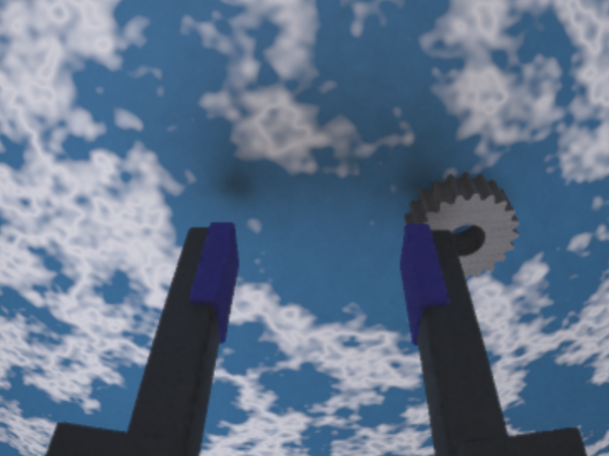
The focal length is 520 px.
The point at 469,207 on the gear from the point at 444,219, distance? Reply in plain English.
Looks like 9 mm.

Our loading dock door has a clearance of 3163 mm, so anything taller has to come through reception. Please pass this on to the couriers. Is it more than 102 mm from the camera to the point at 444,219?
yes

